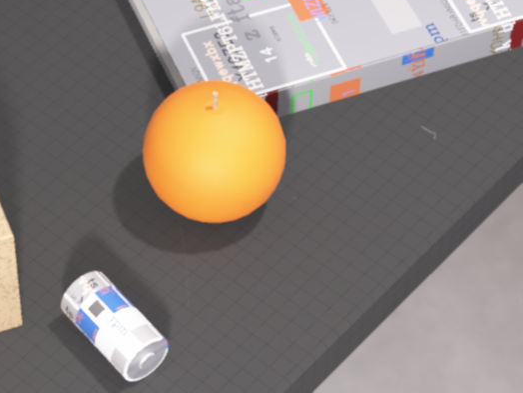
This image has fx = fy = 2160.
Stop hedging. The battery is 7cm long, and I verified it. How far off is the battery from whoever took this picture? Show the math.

Physical size = 7.0 cm (as stated)
Endpoints: (73, 283), (154, 368)
Size in pixels = sqrt((154 - 73)^2 + (368 - 283)^2) = 117 px
Depth = focal length * physical size / size in pixels = 2160 * 7.0 / 117 = 129.2 cm
